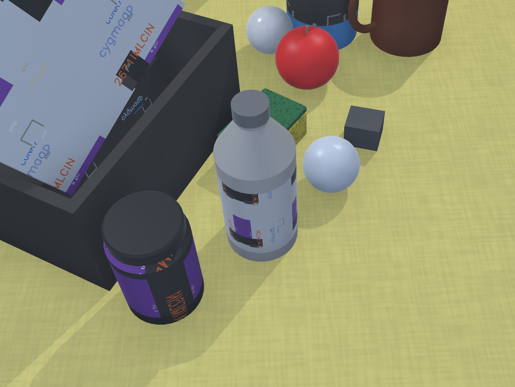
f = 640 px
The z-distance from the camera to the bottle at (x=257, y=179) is 51.5 cm.
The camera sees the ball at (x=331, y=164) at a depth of 61.3 cm.
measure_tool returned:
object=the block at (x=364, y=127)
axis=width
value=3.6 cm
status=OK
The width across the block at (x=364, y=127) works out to 3.6 cm.
